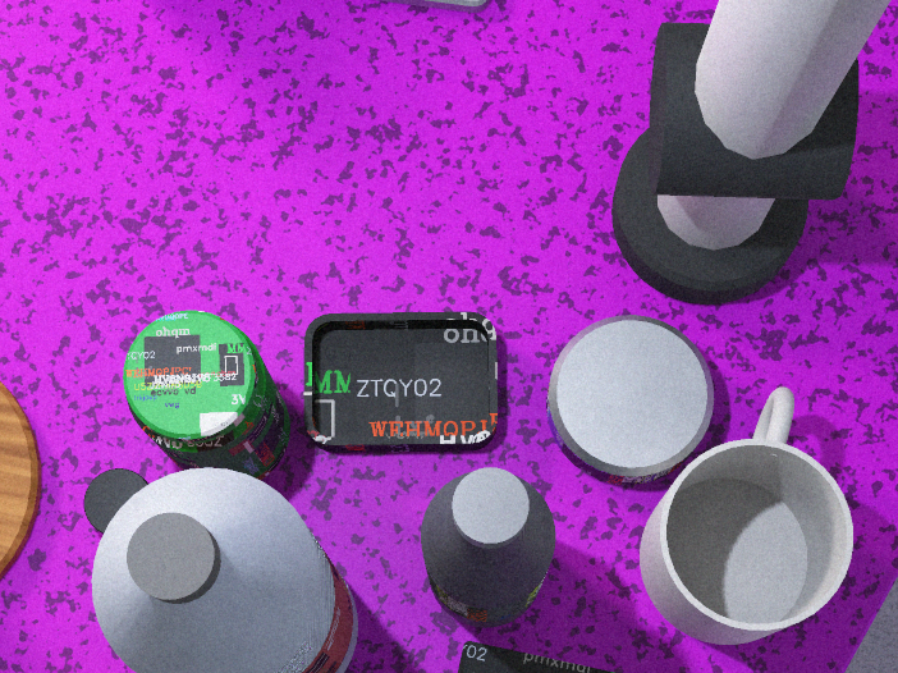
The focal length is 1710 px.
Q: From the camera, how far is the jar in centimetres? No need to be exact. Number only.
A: 77
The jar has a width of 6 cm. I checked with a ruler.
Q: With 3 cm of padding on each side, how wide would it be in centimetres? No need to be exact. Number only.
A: 12
